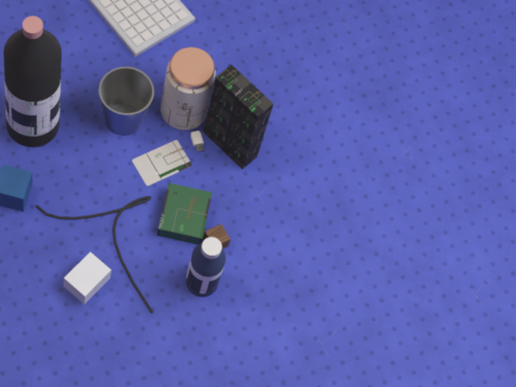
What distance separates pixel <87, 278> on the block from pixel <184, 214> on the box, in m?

approx. 0.19 m

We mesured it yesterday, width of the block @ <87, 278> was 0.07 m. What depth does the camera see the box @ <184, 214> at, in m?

approx. 2.39 m

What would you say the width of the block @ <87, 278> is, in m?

0.07 m

